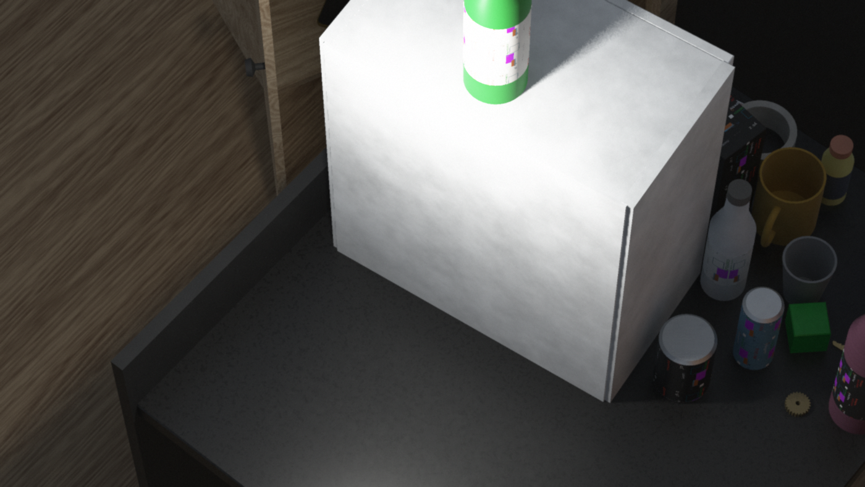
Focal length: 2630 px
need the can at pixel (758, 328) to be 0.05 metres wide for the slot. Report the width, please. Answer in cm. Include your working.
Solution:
Depth ≈ 334.3 cm
Opposite edges: (737, 324), (777, 332)
Size in the image = √((777 - 737)² + (332 - 324)²) = 41 px
Physical size = depth × size in the image / focal length = 334.3 × 41 / 2630 = 5.2 cm
